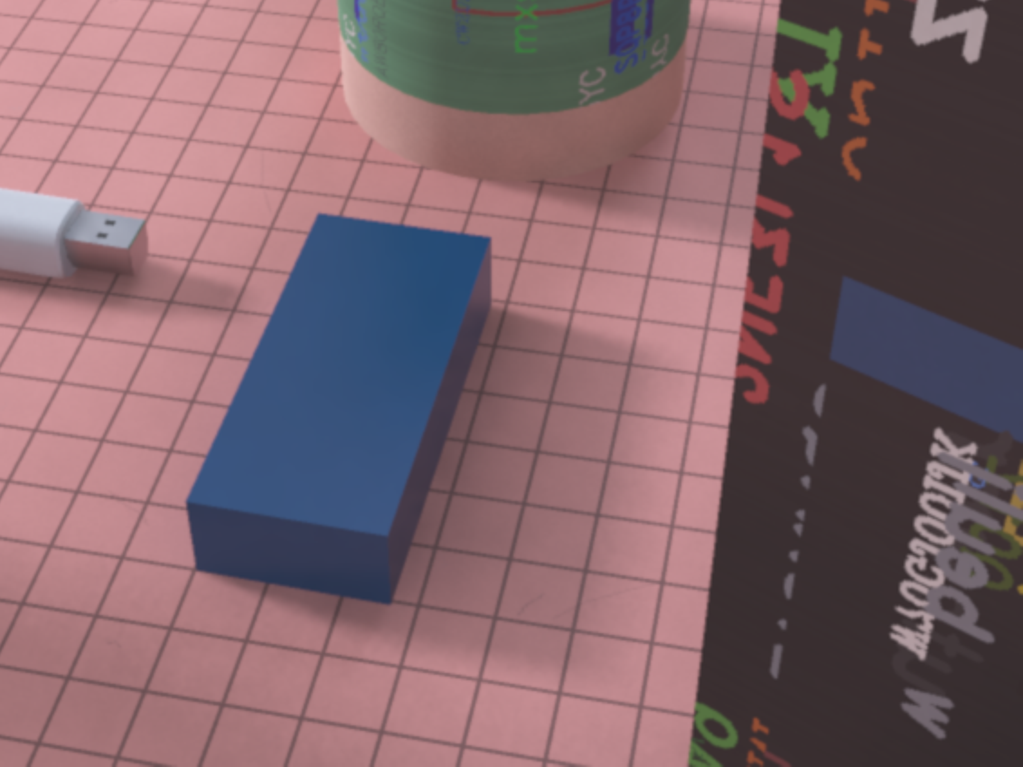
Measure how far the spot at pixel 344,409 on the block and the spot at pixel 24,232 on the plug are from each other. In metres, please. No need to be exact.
0.07 m
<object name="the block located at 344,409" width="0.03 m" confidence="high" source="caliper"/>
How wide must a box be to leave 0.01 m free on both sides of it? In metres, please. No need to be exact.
0.05 m
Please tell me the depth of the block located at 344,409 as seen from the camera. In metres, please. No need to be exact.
0.27 m
